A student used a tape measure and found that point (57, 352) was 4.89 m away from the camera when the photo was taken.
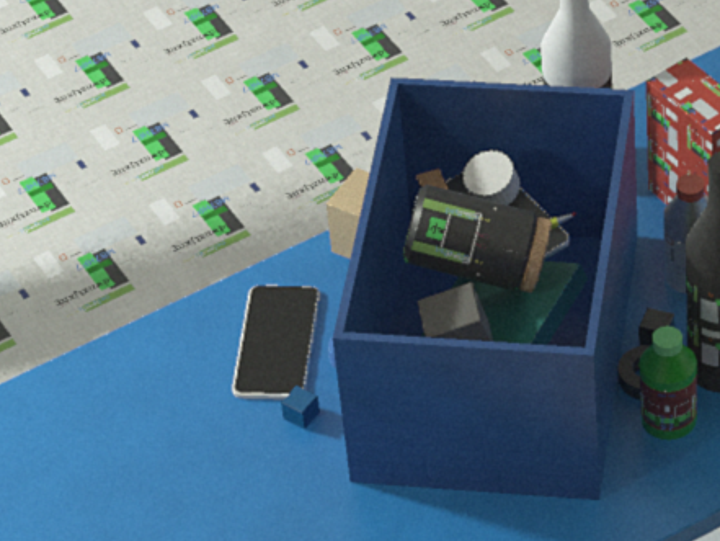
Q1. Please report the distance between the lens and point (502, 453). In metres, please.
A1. around 3.48 m

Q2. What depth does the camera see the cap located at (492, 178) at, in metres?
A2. around 3.6 m

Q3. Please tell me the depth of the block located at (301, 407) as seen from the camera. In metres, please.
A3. around 3.59 m

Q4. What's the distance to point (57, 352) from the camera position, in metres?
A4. 4.89 m

